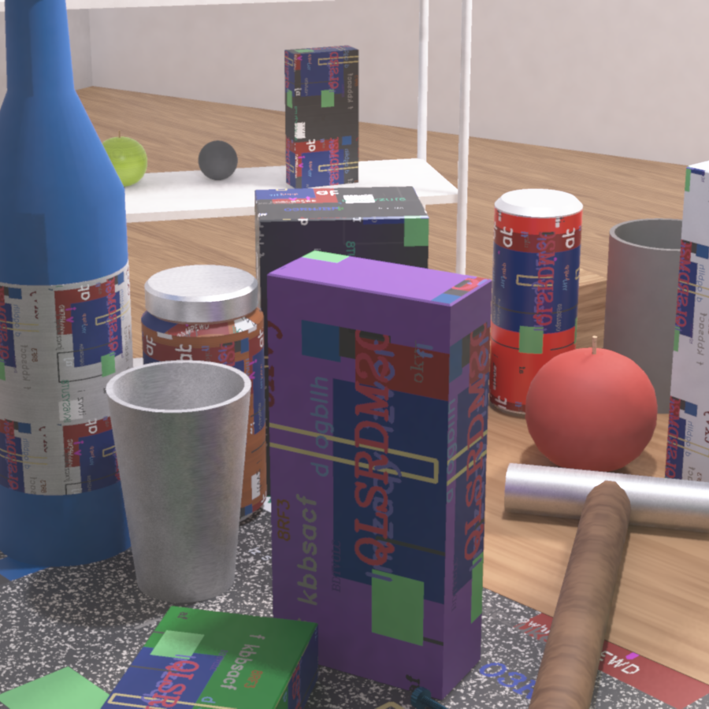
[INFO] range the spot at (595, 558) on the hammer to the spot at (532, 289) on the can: 9.6 in.
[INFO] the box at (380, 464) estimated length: 7.4 in.
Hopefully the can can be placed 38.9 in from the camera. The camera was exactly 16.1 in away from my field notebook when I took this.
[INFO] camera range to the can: 40.1 in.
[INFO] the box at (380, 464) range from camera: 28.4 in.
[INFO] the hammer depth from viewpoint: 32.2 in.
